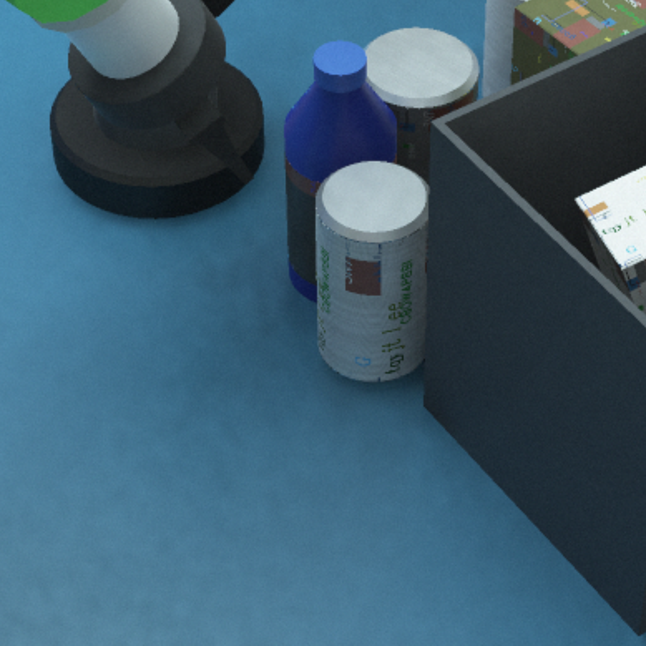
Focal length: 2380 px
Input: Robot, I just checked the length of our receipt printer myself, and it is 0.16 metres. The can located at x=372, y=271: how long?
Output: 0.13 metres.
